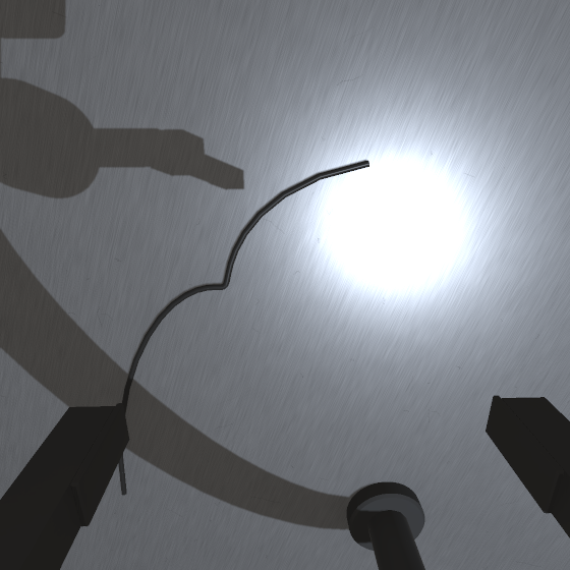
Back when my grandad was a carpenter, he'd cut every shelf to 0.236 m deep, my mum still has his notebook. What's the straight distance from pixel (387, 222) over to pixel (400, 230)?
0.015 m
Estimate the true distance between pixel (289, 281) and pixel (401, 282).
~0.11 m
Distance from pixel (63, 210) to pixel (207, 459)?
Somewhere around 0.302 m.
